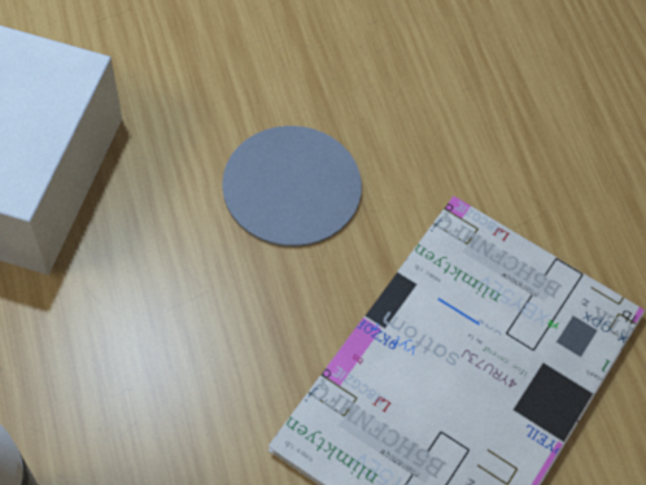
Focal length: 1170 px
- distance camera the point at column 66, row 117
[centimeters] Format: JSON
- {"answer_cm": 74.4}
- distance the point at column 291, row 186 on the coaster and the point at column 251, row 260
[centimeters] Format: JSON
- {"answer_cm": 6.2}
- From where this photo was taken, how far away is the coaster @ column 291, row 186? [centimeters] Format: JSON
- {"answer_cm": 80.8}
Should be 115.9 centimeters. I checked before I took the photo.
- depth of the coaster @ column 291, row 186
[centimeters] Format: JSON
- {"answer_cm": 115.9}
